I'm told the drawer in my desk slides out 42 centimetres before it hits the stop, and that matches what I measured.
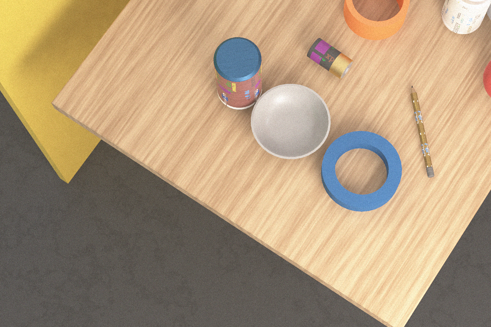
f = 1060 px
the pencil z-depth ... 153 centimetres.
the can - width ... 6 centimetres.
